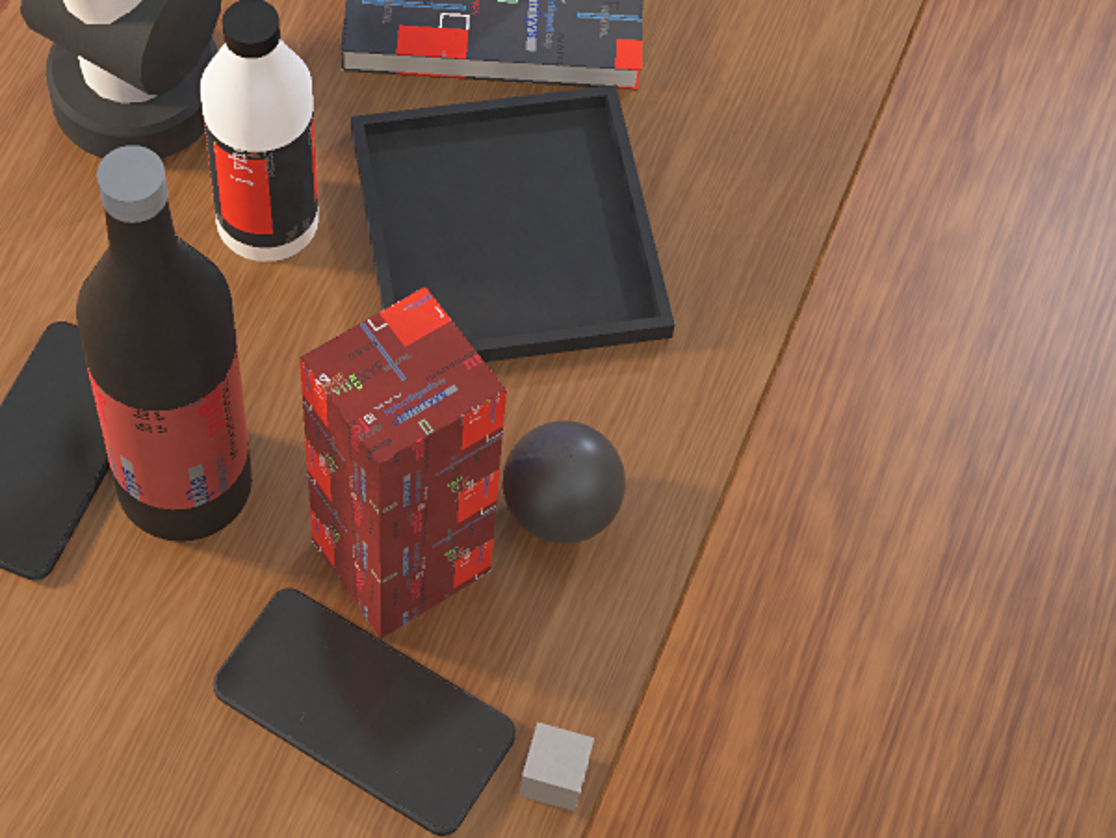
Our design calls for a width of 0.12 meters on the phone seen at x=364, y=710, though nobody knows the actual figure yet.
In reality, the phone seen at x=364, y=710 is 0.072 meters wide.
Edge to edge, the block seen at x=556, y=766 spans 0.029 meters.
